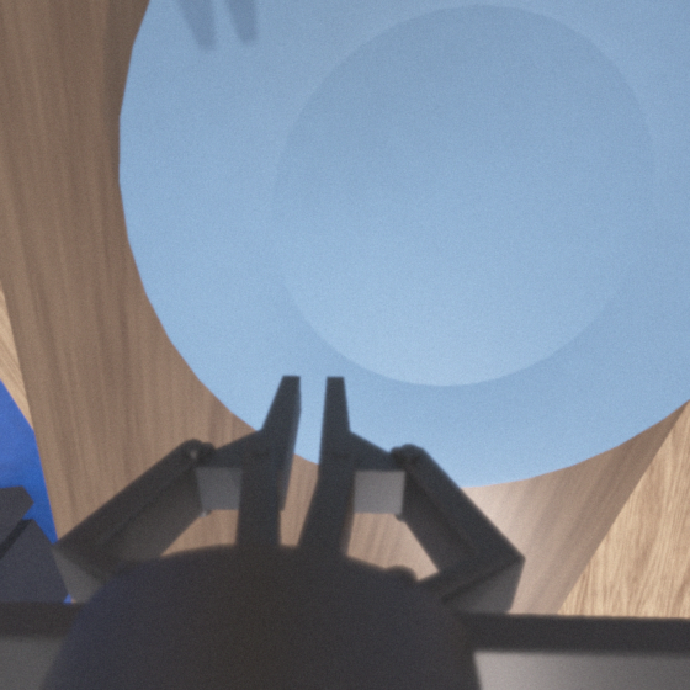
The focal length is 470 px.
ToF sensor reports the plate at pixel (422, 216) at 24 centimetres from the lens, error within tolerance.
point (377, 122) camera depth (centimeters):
22
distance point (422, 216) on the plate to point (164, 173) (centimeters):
12.7
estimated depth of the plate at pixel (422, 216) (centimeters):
24
